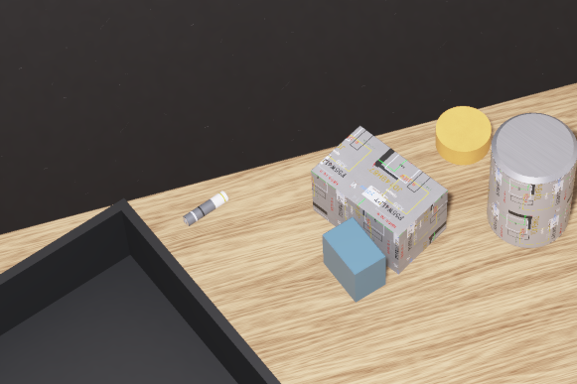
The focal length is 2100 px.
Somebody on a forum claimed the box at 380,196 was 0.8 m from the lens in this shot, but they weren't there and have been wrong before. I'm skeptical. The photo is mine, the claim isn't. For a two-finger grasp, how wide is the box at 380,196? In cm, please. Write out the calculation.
Depth ≈ 182.5 cm
Edges: (359, 223), (407, 161)
Size in the image = √((407 - 359)² + (223 - 161)²) = 78 px
Actual size = depth × size in the image / focal length = 182.5 × 78 / 2100 = 6.8 cm
